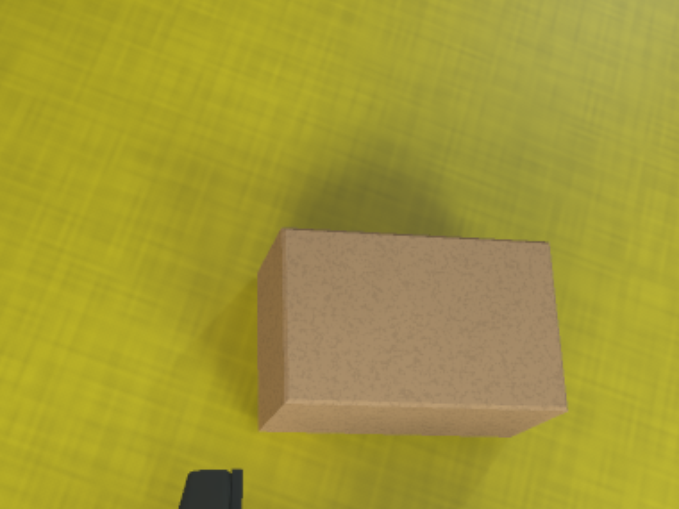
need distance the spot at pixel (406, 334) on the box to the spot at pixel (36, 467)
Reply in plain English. It comes to 90 millimetres.
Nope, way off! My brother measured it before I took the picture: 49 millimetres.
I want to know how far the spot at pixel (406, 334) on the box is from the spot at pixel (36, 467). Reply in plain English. Based on your figure, 49 millimetres.
